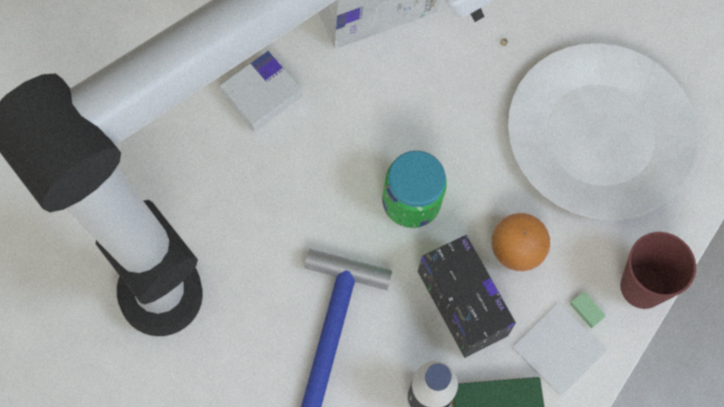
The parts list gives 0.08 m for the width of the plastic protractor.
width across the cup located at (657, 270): 0.1 m
